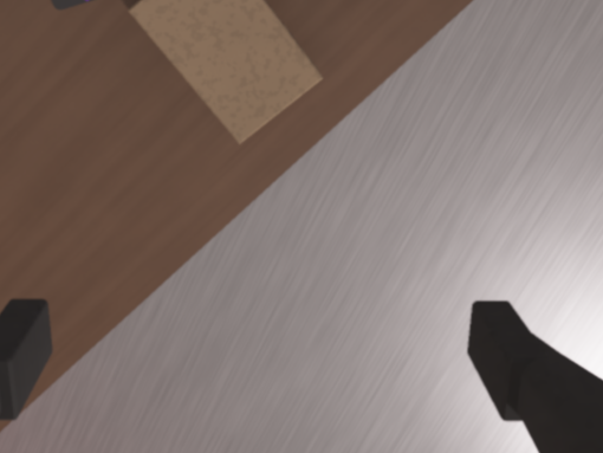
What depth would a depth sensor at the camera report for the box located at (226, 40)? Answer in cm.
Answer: About 36.1 cm
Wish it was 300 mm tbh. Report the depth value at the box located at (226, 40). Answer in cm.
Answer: About 36.1 cm
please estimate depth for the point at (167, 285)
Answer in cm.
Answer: About 43.6 cm
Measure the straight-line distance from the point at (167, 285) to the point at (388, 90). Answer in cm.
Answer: About 16.1 cm
